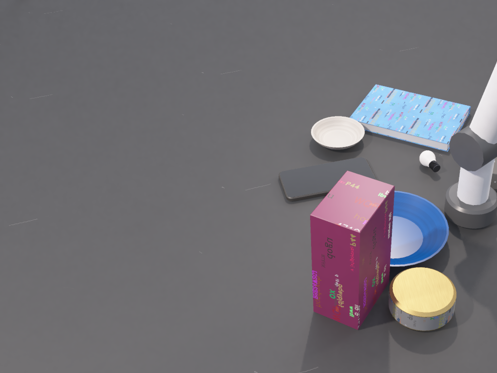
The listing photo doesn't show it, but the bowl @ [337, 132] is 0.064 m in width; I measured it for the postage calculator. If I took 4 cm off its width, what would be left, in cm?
2.4
